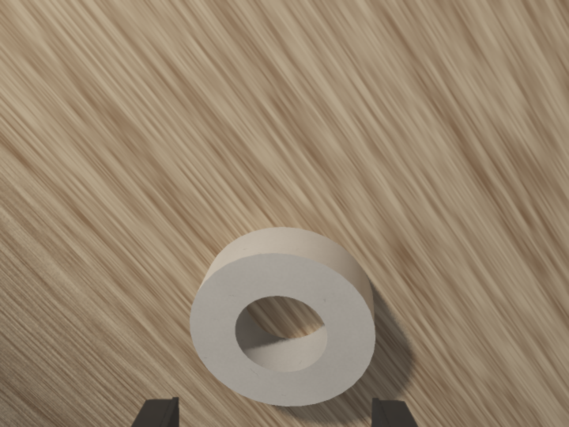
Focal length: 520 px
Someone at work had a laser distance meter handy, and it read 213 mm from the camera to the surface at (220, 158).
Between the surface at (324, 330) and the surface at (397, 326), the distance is 34 mm.
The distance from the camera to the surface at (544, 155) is 196 mm.
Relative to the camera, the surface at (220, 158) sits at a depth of 213 mm.
